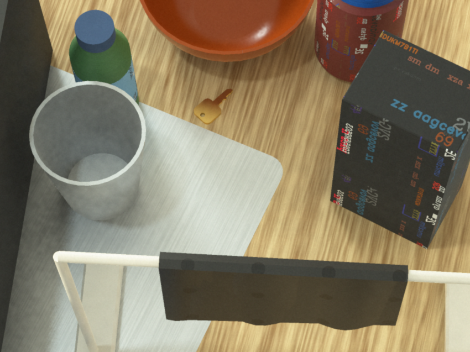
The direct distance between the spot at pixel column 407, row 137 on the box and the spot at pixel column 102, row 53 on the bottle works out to 25 cm.
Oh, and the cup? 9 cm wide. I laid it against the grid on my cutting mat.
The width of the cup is 9 cm.
